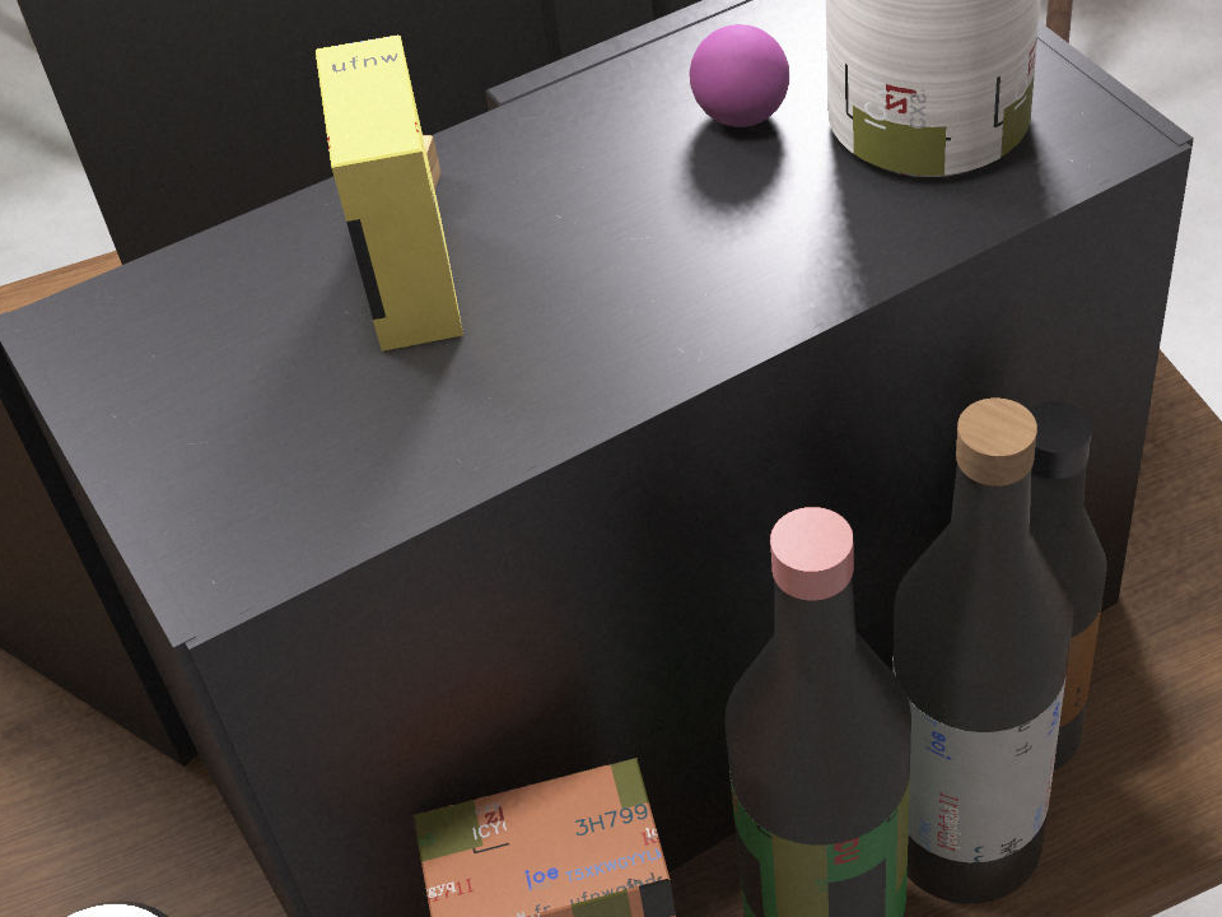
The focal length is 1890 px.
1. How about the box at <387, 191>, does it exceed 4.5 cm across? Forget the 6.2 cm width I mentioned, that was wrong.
No.
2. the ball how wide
4.1 cm.
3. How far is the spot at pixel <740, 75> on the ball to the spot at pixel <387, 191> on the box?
17.6 cm.
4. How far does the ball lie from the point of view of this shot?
78.5 cm.
